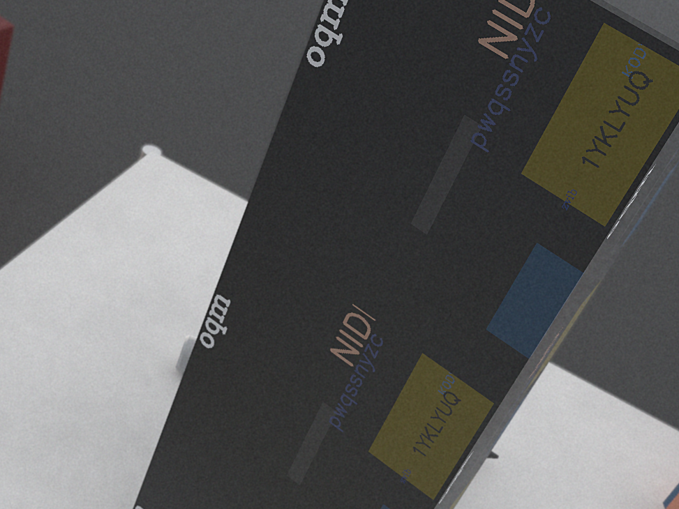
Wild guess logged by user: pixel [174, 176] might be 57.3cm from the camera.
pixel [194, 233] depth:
44.2cm
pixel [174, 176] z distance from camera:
46.9cm
